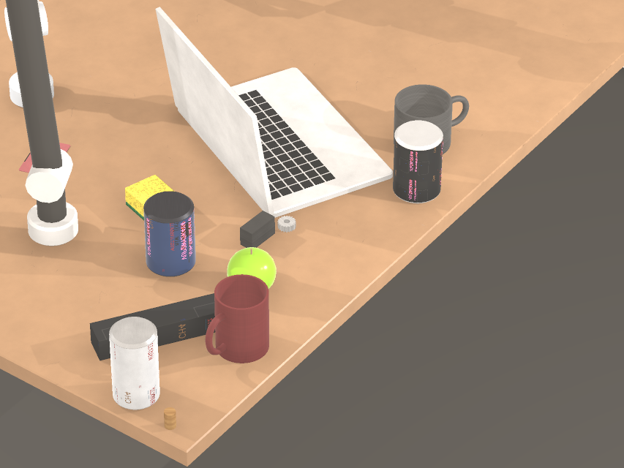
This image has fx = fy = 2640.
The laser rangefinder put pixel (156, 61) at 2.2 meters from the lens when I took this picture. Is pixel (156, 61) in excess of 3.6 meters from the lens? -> no
